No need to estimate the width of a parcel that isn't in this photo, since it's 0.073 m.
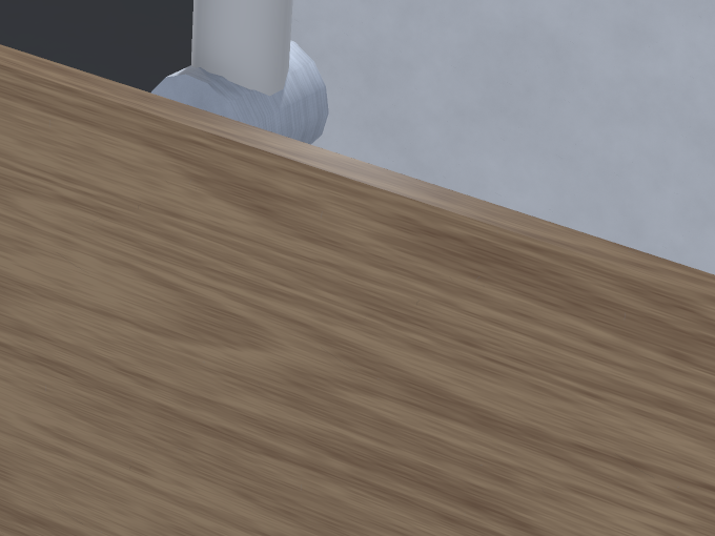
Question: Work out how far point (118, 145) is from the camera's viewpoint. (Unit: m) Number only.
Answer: 1.3

